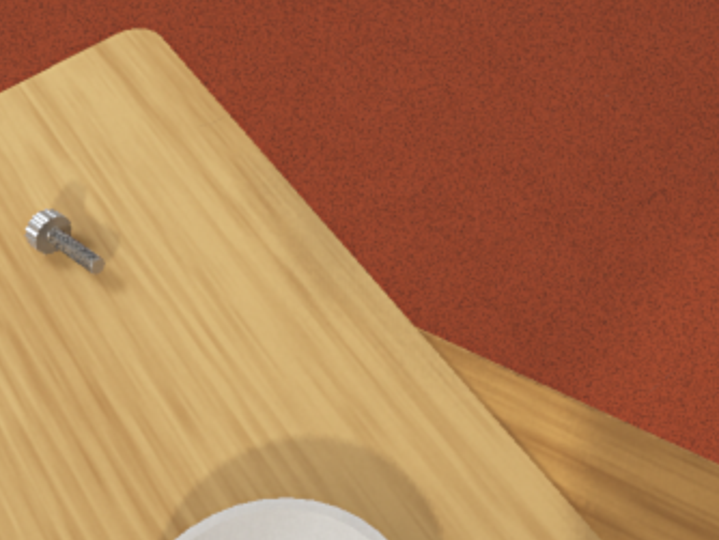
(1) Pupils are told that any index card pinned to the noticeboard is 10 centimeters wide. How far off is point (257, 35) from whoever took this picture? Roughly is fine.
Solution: Depth: 172 centimeters.
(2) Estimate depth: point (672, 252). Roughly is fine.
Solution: Its depth is about 135 centimeters.
